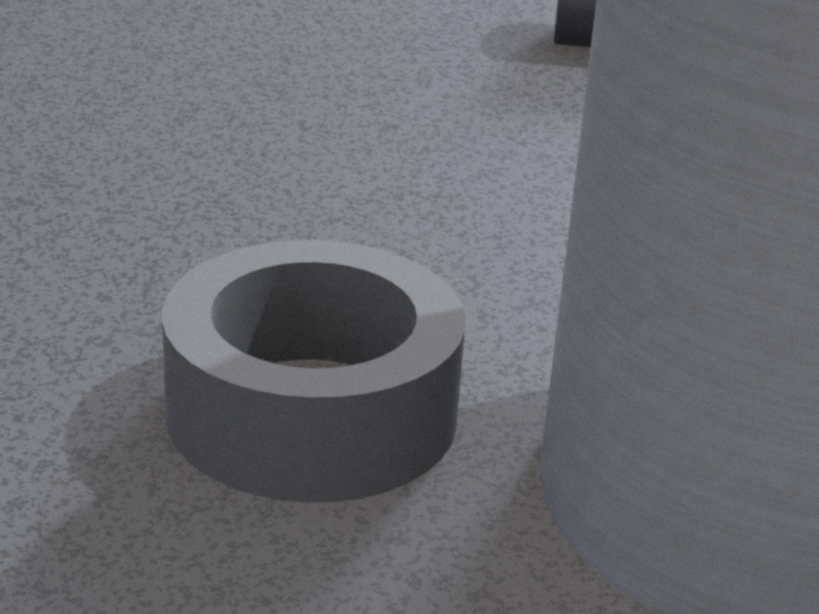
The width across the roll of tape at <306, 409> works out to 4.5 centimeters.
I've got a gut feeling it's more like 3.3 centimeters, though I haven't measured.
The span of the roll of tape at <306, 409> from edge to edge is 4.5 centimeters.
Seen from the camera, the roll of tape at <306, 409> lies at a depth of 22.7 centimeters.
